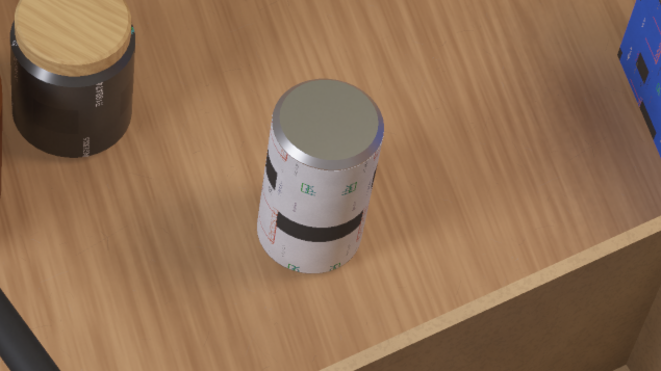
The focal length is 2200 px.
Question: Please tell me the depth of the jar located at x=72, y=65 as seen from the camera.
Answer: 1323 mm.

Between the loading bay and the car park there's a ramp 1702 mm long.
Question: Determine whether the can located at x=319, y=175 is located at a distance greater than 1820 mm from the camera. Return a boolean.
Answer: False

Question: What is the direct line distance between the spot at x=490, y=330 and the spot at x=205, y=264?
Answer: 240 mm.

